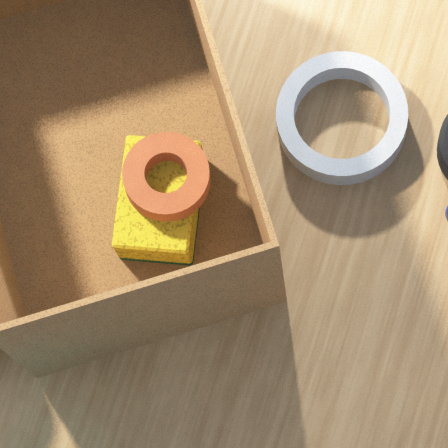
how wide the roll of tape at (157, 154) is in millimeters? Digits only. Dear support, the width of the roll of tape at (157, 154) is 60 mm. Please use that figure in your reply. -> 60
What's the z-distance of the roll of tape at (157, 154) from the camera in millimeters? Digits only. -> 986
